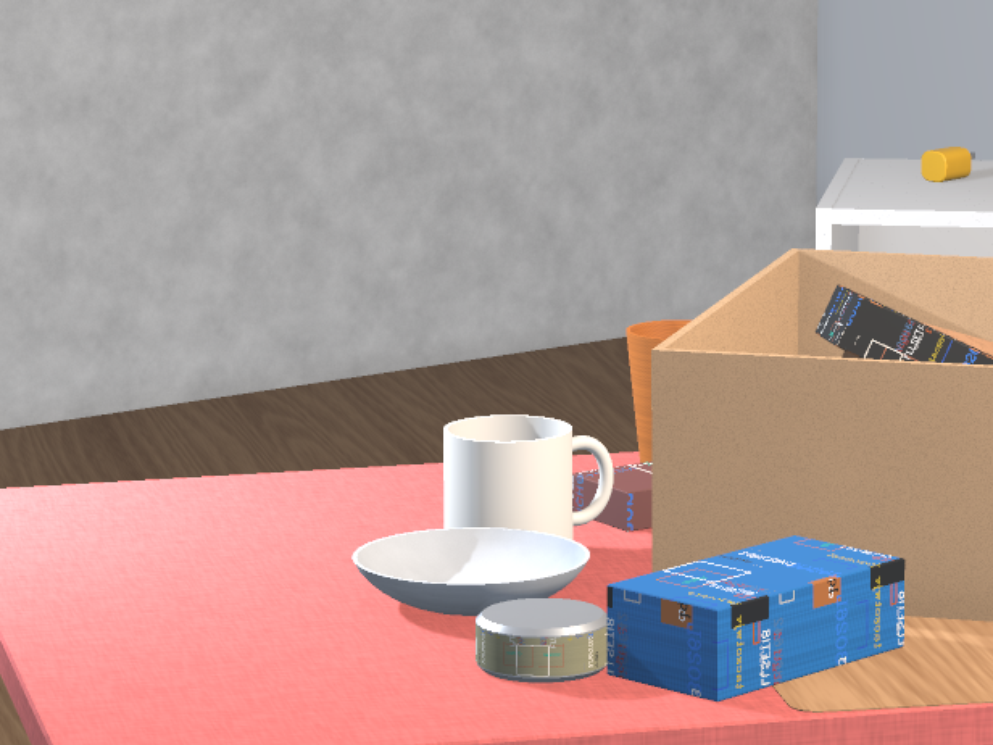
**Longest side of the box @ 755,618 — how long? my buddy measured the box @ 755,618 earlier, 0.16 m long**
0.16 m

